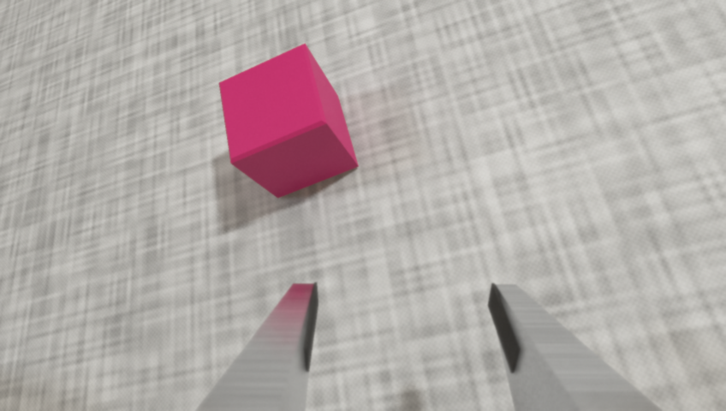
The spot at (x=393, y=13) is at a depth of 0.23 m.
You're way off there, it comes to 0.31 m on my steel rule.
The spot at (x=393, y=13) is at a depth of 0.31 m.
